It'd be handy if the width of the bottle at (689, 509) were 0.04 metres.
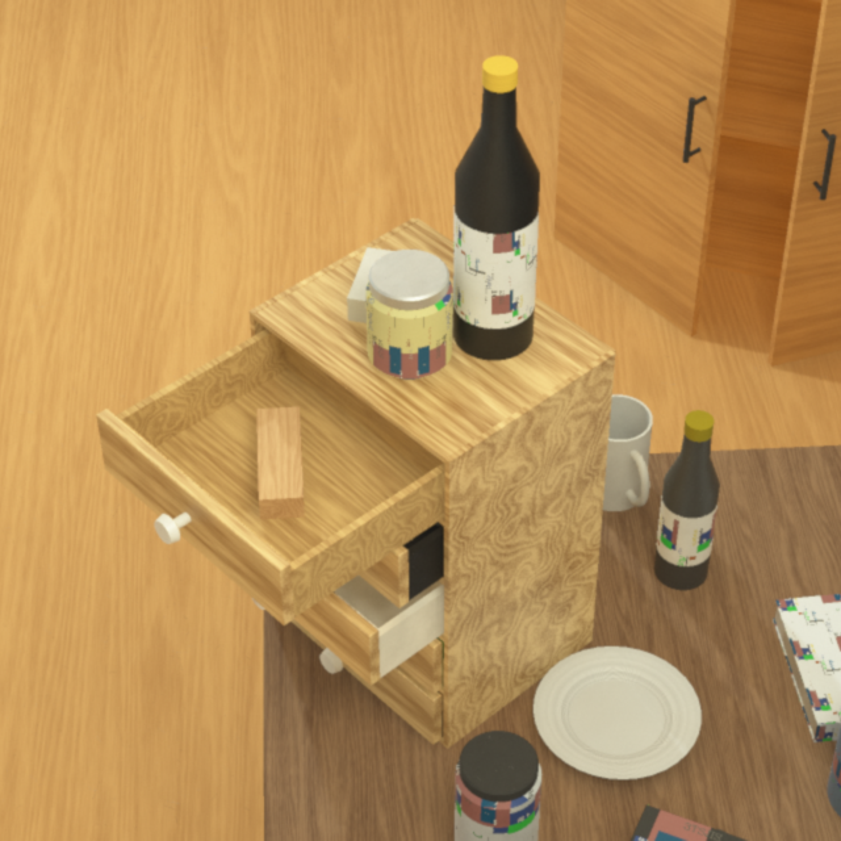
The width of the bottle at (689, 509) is 0.06 metres.
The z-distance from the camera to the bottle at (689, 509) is 2.15 metres.
